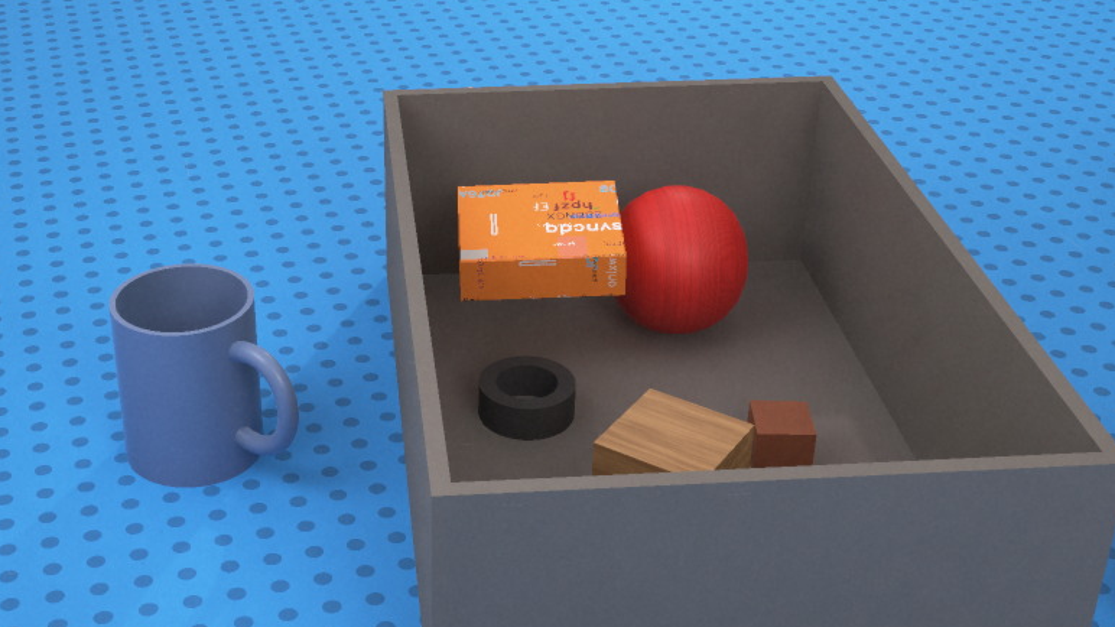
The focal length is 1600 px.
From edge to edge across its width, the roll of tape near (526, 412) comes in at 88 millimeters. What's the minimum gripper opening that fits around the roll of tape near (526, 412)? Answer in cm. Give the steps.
Real size = 8.8 cm (from the question)
No estimate is needed, so the answer is 8.8 cm.
